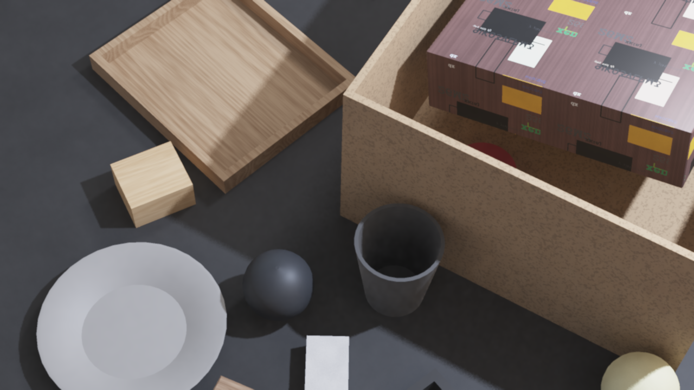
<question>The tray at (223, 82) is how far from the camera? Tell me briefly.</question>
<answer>112 centimeters from the camera.</answer>
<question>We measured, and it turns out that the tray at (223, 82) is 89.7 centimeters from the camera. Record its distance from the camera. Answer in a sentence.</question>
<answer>It's 89.7 centimeters away.</answer>
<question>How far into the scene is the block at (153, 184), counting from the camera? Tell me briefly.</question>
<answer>Depth: 82.3 centimeters.</answer>
